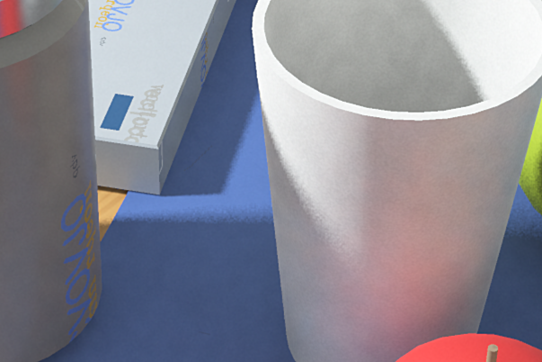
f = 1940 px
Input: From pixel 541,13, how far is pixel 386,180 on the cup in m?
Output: 0.065 metres
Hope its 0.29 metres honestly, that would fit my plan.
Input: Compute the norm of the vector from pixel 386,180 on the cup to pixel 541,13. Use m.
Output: 0.065 metres
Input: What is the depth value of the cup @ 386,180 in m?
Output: 0.498 metres
